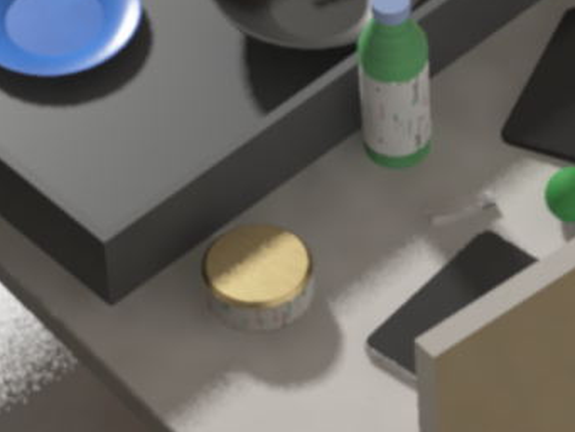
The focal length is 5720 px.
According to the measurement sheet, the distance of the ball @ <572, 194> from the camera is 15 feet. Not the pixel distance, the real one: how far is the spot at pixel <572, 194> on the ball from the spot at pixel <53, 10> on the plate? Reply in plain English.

1.6 feet

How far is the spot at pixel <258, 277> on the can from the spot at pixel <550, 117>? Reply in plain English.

Straight line: 1 foot.

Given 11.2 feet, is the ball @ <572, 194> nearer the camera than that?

No

